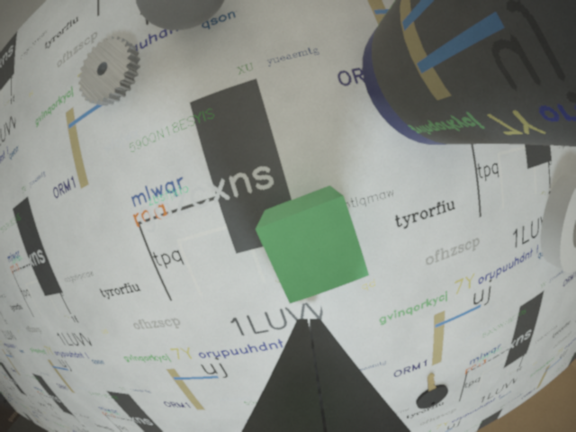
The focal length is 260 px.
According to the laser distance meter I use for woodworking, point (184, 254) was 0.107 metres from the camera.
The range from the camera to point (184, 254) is 0.107 metres.
